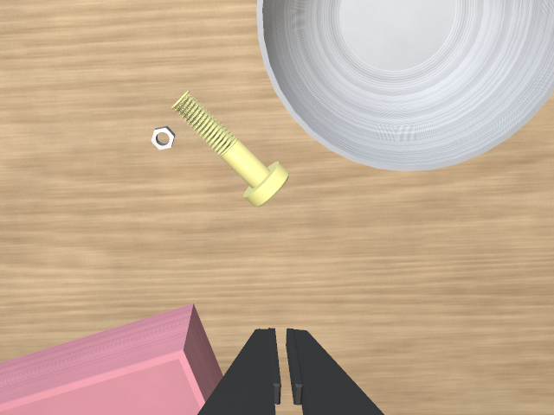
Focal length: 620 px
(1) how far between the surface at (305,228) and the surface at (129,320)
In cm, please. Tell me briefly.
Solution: Roughly 13.8 cm.
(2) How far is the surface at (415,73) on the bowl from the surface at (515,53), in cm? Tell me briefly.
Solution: 5.5 cm
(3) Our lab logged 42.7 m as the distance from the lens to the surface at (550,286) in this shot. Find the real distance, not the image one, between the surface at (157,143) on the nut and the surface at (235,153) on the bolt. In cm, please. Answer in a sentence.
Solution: That's roughly 5.2 cm.
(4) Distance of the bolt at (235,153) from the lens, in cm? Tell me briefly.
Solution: 37 cm.
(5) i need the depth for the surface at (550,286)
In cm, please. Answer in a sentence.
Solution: I think there's been a mix-up: it looks like 42.7 cm, not 42.7 m.
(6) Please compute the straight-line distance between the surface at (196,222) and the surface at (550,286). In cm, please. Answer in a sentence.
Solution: It comes to 24 cm.
